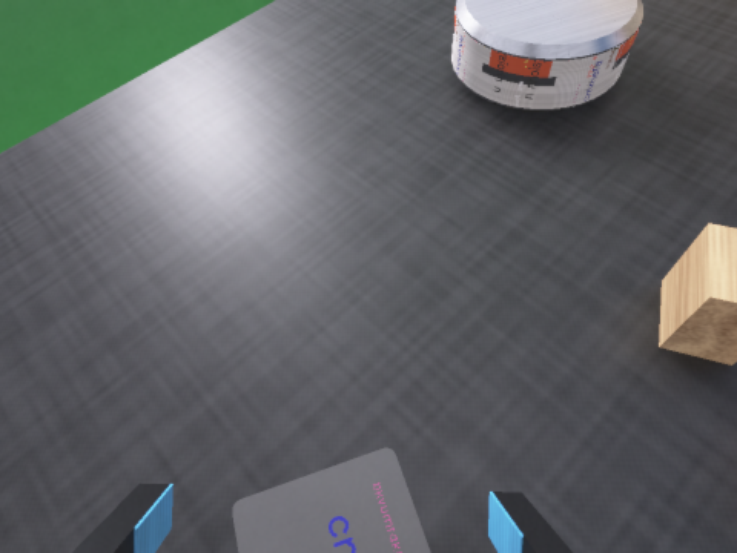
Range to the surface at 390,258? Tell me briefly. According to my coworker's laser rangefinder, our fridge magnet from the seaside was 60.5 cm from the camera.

It's 19.9 cm away.

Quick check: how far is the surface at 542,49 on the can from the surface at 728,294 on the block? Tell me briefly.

About 12.7 cm apart.

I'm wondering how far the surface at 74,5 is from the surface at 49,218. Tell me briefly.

The distance is about 232 cm.

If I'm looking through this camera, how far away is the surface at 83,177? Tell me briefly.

It's 23.9 cm away.

